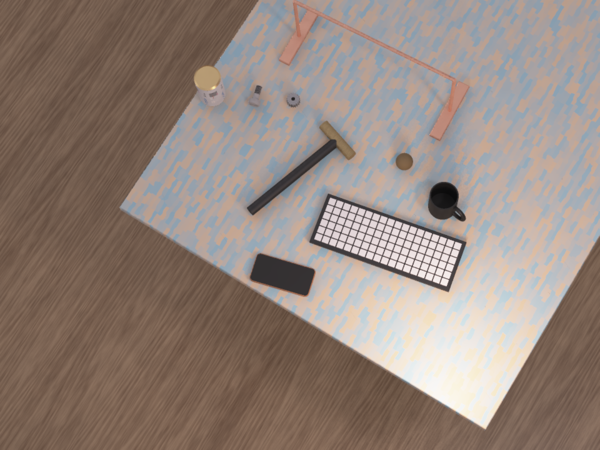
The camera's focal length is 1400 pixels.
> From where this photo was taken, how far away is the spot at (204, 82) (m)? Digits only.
3.4
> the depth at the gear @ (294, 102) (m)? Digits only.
3.48
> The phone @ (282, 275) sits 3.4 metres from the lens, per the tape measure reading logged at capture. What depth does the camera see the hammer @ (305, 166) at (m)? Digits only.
3.45
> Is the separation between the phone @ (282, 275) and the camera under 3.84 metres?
Yes.
